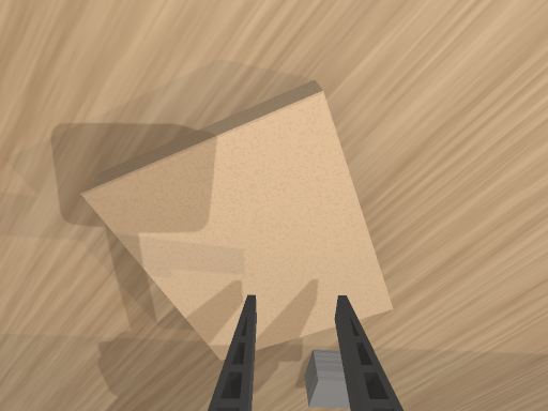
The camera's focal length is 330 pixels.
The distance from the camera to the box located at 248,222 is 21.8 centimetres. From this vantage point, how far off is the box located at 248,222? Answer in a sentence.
Measured from the camera, the box located at 248,222 is 21.8 centimetres away.

